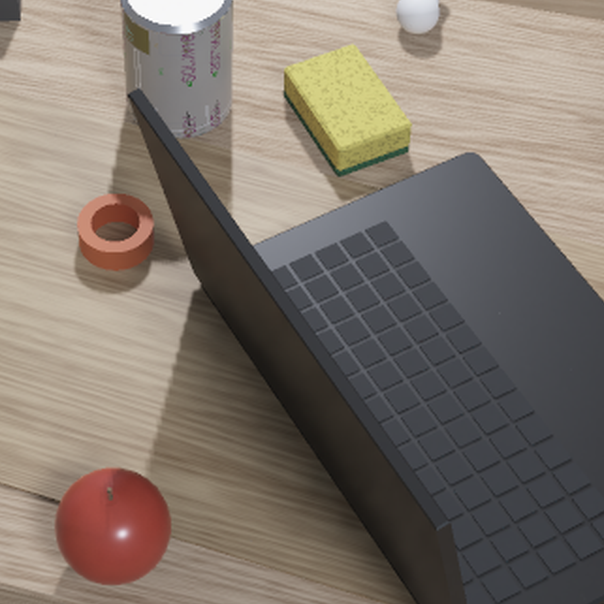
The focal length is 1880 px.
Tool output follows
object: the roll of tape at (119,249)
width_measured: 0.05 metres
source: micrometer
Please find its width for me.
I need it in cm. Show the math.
True span ≈ 5.0 cm (as stated)
No estimate is needed, so the answer is 5.0 cm.
